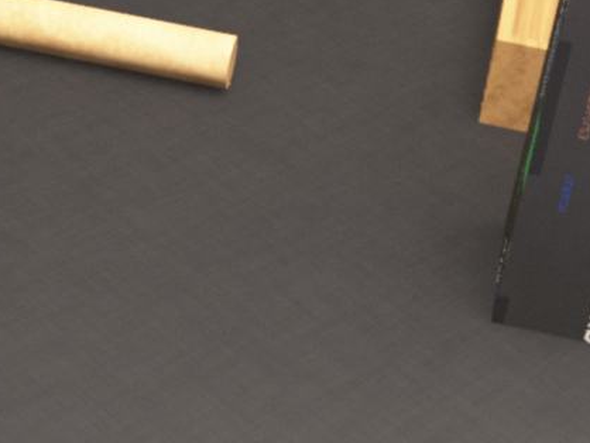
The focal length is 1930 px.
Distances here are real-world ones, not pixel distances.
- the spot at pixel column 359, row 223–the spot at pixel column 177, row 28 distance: 13.4 cm
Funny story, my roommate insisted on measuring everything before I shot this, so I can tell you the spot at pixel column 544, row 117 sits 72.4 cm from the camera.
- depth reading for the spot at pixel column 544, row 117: 72.4 cm
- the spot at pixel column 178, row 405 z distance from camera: 72.6 cm
